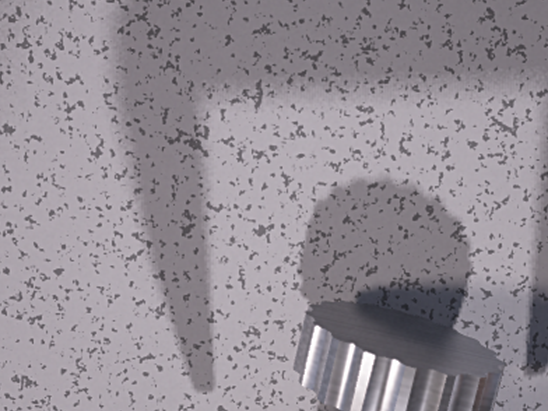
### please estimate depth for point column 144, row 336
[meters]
Somewhere near 0.116 m.

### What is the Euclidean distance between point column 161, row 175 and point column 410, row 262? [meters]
About 0.06 m apart.

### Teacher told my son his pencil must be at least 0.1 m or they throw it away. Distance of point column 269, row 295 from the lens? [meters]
I'd say 0.114 m.

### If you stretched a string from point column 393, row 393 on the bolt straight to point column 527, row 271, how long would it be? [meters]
Around 0.055 m, point to point.

